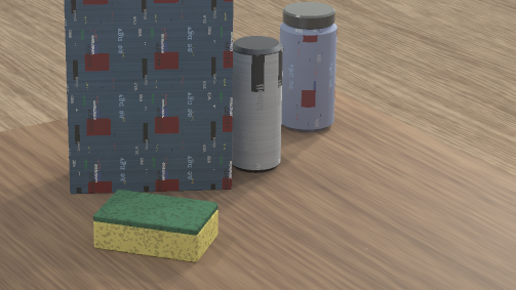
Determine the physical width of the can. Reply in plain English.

The span of the can from edge to edge is 0.05 meters.

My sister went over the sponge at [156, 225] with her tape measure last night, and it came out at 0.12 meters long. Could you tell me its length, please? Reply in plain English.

The longest visible dimension of the sponge at [156, 225] is 0.12 meters.

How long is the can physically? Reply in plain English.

The span of the can along its longest direction is 0.14 meters.

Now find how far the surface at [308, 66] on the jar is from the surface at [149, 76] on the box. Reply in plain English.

Straight-line distance, the surface at [149, 76] on the box to the surface at [308, 66] on the jar: 0.24 meters.

